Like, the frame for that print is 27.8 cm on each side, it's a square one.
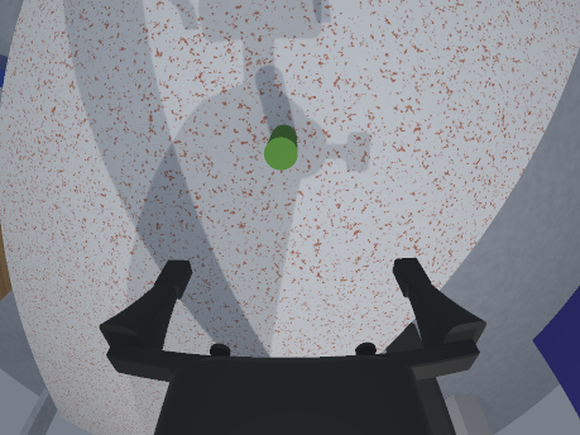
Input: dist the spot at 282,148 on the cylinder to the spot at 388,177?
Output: ~12 cm
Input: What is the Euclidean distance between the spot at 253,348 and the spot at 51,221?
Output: ~31.4 cm
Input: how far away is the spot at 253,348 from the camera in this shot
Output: ~35.7 cm
